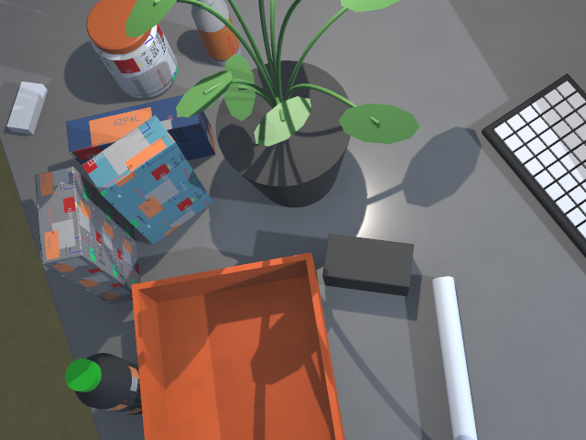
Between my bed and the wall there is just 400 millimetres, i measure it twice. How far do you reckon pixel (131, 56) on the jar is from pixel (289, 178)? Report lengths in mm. 258 millimetres
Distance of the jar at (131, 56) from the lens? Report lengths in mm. 862 millimetres
